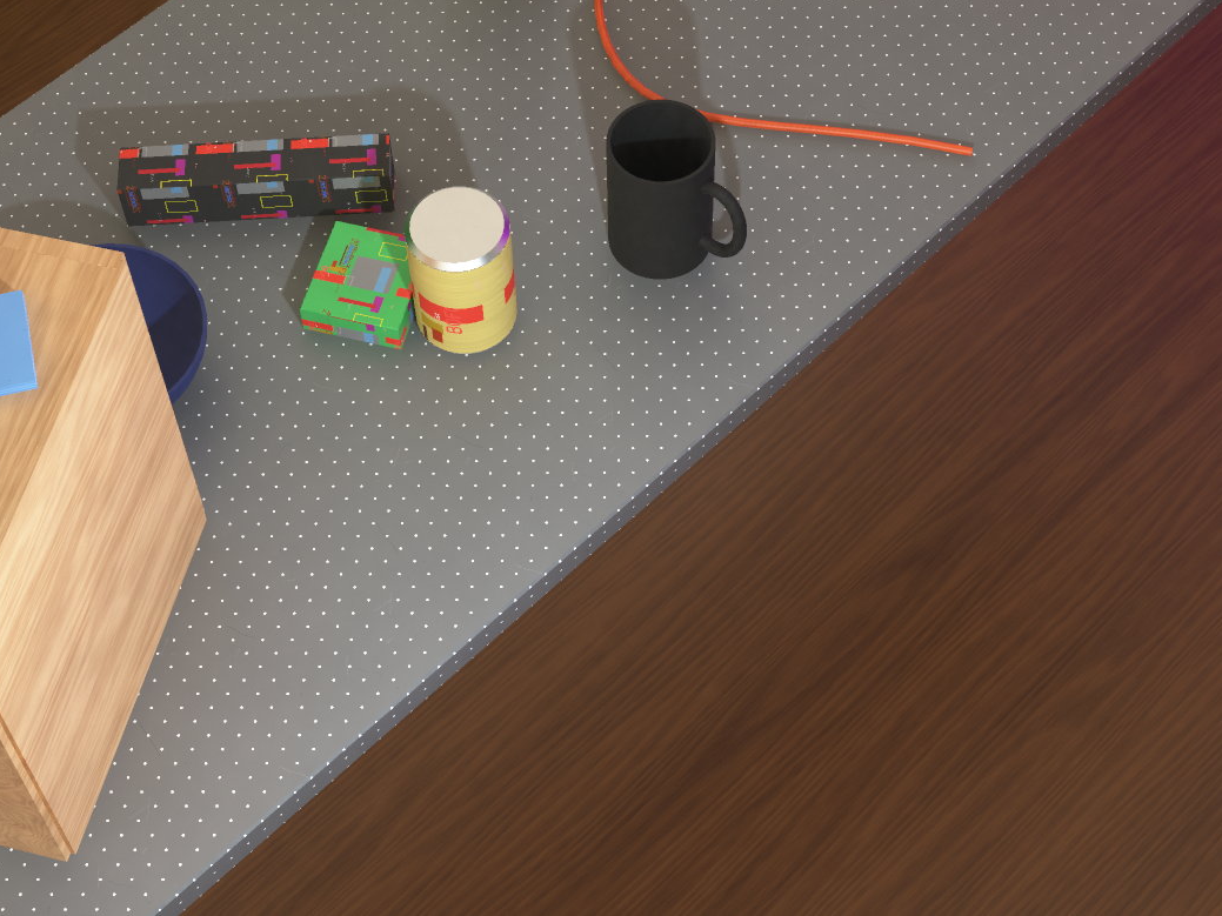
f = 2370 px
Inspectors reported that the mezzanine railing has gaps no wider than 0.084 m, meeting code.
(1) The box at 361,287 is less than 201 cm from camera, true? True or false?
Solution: true
